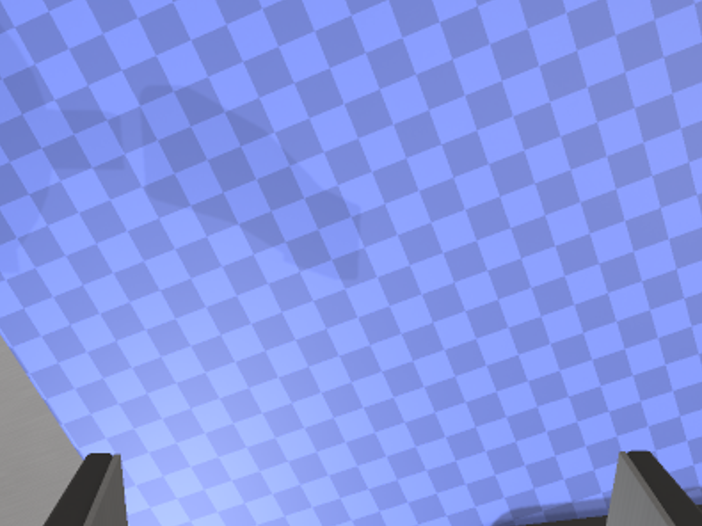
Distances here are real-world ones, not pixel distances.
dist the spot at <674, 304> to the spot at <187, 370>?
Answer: Around 13.9 centimetres
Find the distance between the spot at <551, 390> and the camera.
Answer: Around 20.4 centimetres
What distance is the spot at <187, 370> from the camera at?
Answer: Around 19.9 centimetres
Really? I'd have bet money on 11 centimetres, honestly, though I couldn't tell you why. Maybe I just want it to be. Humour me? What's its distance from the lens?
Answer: Around 19.9 centimetres
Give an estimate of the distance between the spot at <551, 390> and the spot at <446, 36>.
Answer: Around 10.7 centimetres
